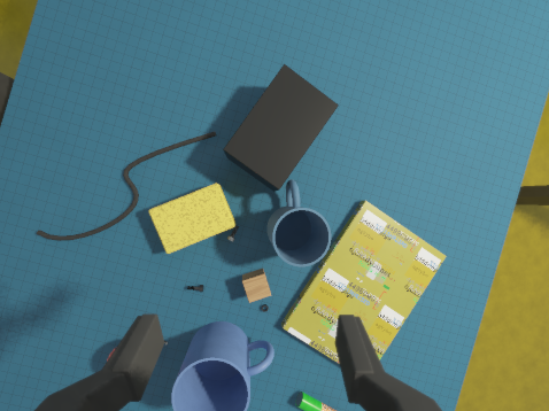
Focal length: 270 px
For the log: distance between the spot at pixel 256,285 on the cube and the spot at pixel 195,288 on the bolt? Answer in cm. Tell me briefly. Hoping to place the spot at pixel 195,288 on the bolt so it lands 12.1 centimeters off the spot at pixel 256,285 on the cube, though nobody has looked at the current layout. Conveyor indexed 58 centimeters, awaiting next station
approx 9.3 centimeters

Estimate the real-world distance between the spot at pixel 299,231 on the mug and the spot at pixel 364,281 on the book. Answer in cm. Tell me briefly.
It's about 12.5 centimeters.

